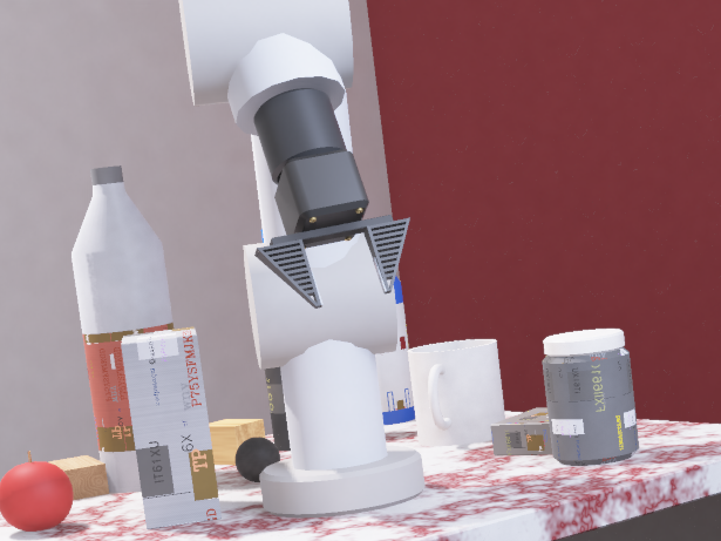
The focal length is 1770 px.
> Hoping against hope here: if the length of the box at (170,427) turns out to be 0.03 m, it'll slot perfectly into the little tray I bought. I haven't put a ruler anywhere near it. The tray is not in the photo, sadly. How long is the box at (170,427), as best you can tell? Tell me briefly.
The overall length of the box at (170,427) works out to 0.16 m.
